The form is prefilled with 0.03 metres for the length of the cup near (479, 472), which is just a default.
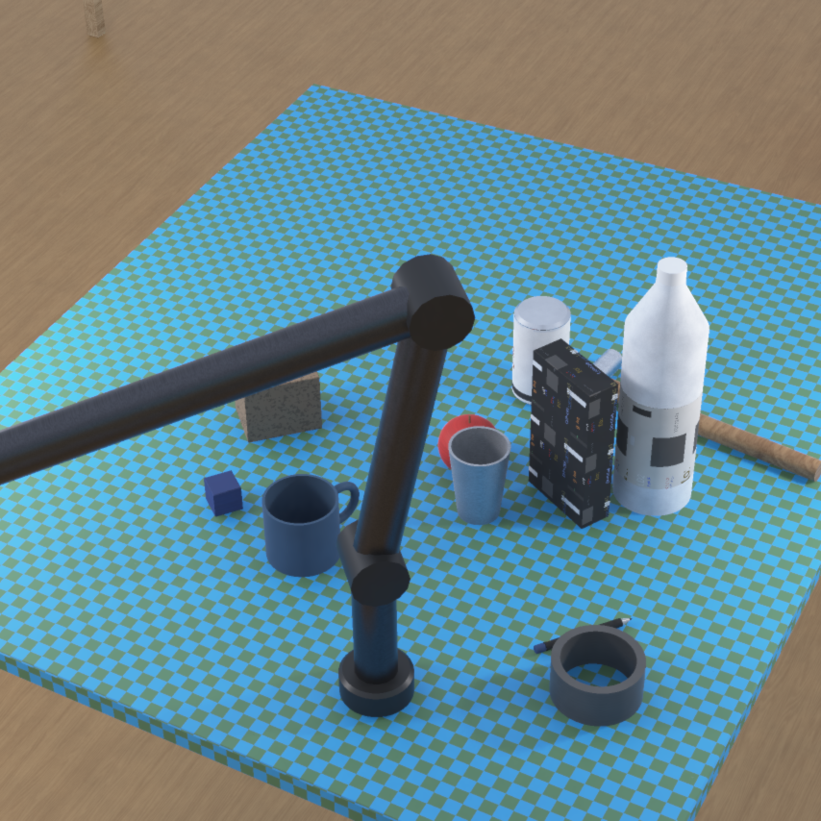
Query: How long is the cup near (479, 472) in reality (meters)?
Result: 0.11
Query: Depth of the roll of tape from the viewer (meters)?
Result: 1.87
